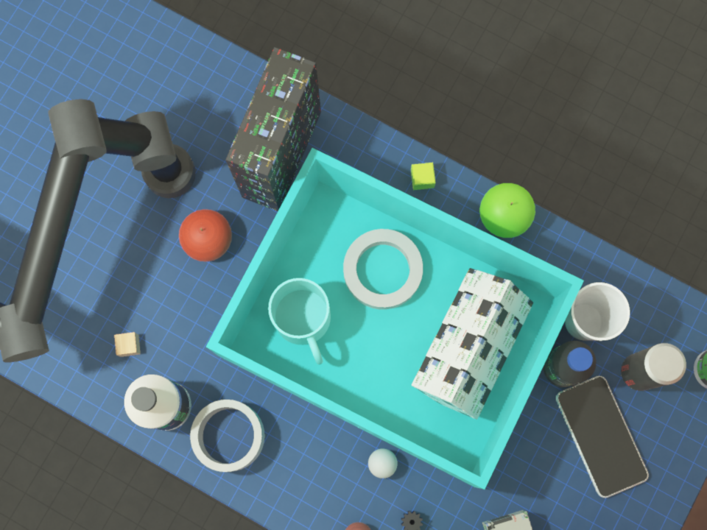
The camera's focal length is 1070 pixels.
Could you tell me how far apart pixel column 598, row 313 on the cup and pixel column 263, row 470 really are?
As the crow flies, pixel column 598, row 313 on the cup to pixel column 263, row 470 is 0.52 m.
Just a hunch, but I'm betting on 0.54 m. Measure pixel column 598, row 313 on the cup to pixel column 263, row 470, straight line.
The direct distance between pixel column 598, row 313 on the cup and pixel column 263, row 470 works out to 0.52 m.
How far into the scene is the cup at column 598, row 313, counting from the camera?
Along the camera's viewing axis, the cup at column 598, row 313 is 1.5 m out.
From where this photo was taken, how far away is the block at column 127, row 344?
The block at column 127, row 344 sits 1.48 m from the camera.
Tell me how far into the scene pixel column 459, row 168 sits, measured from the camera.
Relative to the camera, pixel column 459, row 168 sits at a depth of 1.55 m.
